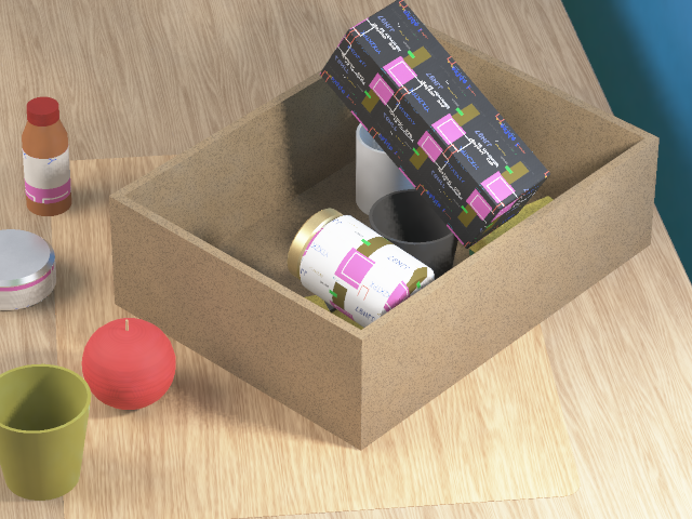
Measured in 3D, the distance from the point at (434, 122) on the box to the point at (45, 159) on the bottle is 39 centimeters.
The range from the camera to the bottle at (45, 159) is 277 centimeters.
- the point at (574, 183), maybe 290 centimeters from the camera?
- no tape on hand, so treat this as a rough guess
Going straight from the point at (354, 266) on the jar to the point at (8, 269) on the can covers 33 centimeters.
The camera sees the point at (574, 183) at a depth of 279 centimeters.
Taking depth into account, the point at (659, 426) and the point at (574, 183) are 32 centimeters apart.
